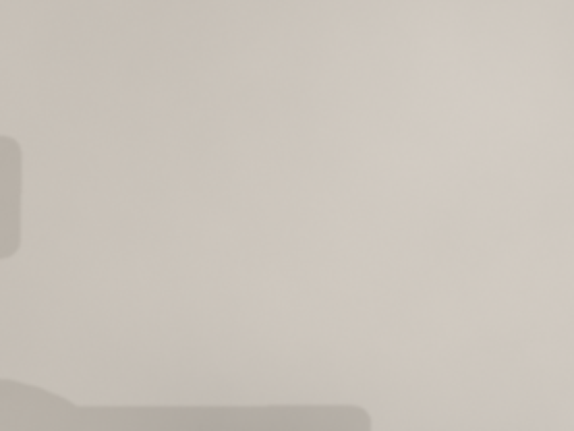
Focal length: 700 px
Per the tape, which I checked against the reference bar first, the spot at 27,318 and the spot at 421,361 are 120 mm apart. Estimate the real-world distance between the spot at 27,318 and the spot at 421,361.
120 mm
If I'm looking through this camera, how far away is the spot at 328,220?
208 mm
